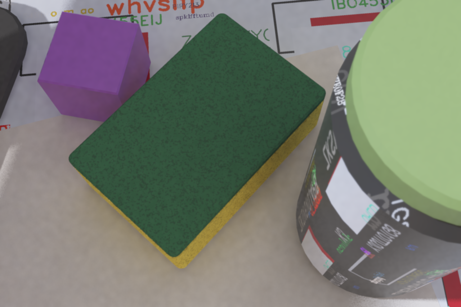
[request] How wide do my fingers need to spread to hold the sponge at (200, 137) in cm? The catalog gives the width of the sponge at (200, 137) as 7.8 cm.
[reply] It's 7.8 cm, as stated.
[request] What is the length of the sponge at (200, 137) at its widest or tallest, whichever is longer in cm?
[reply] It's 11 cm long.
